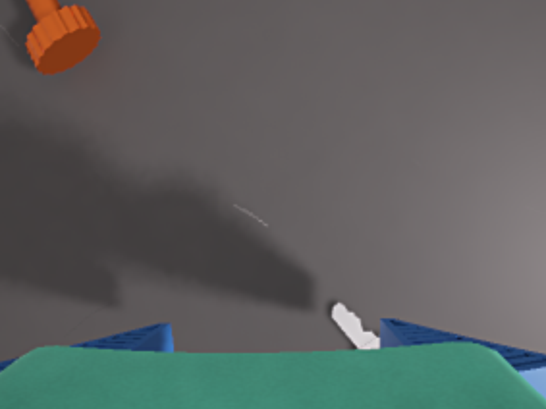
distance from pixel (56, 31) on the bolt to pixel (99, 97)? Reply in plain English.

Straight line: 3.5 cm.

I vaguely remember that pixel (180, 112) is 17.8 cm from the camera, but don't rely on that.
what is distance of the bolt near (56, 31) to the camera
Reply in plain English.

Looks like 14.6 cm.

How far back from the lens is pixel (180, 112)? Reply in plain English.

Somewhere near 17.3 cm.

